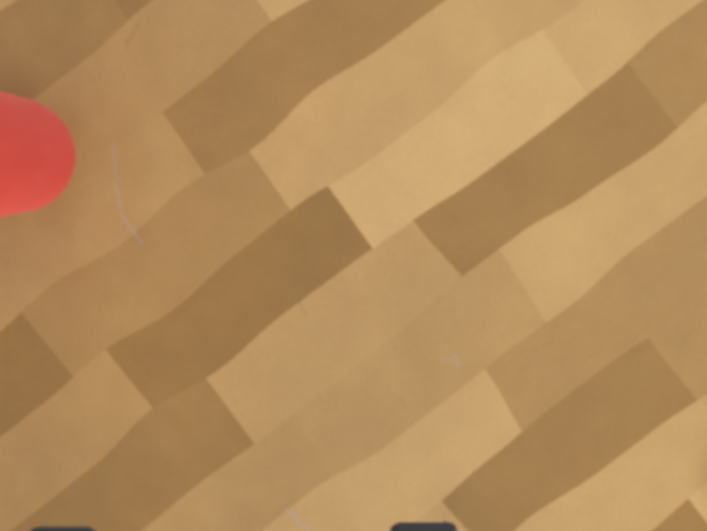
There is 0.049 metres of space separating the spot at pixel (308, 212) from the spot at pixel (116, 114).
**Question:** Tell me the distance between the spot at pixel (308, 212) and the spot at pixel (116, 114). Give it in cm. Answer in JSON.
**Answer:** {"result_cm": 4.9}

